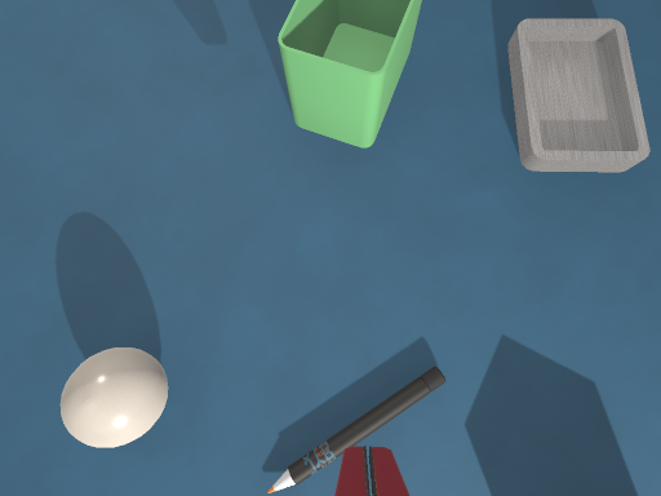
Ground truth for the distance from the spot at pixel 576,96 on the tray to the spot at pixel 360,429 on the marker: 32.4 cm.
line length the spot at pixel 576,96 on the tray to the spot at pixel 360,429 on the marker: 32.4 cm.
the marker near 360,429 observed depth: 25.8 cm.
